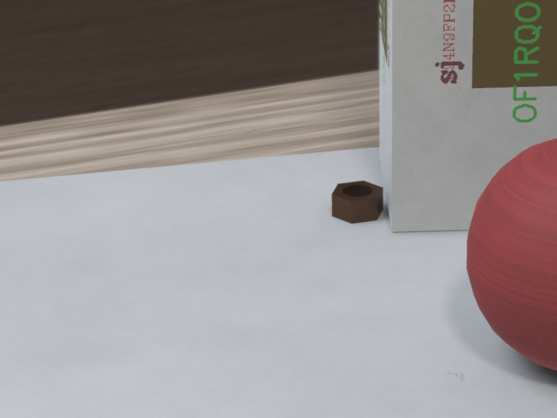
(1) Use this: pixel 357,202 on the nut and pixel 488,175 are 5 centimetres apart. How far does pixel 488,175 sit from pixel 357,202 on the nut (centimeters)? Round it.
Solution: Straight line: 5 centimetres.
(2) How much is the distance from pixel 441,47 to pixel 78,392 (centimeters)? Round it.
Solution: It comes to 18 centimetres.
